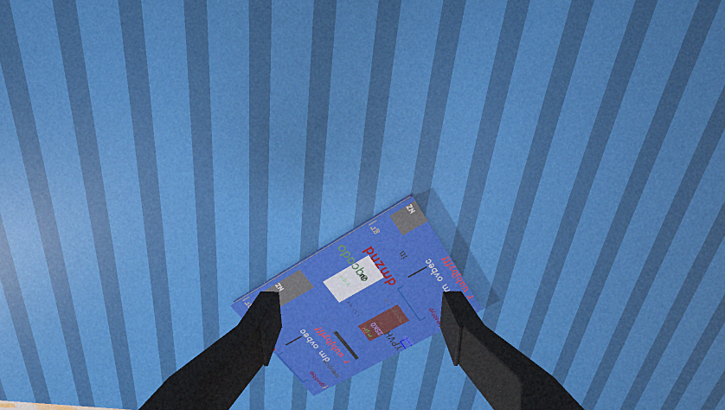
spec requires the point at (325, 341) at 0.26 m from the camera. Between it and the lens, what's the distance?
0.343 m

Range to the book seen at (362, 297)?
0.326 m

